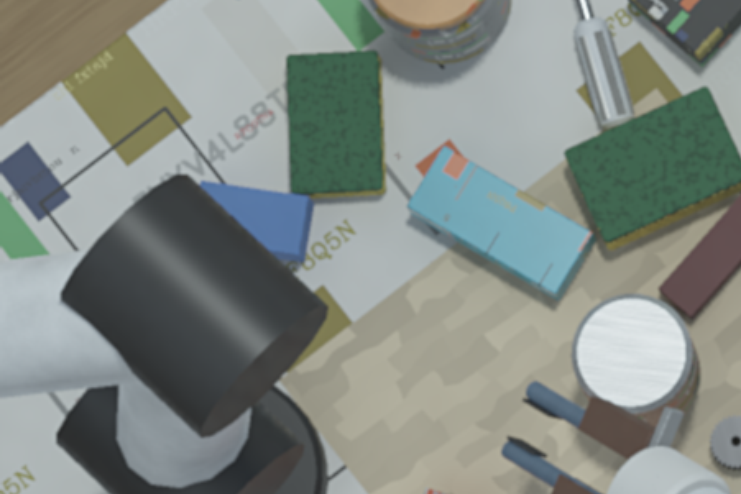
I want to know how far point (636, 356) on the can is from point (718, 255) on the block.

roughly 0.13 m

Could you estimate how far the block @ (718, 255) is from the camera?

roughly 3.53 m

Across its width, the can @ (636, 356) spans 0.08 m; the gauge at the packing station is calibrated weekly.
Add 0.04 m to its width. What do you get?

0.12 m

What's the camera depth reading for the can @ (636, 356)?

roughly 3.42 m

